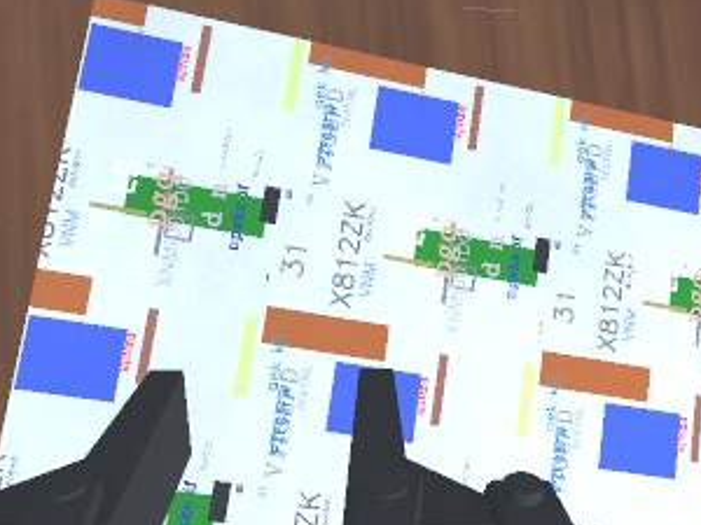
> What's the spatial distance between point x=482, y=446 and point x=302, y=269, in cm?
6.2
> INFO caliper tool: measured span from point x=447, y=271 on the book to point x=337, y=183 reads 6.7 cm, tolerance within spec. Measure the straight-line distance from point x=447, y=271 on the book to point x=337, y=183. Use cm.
6.7
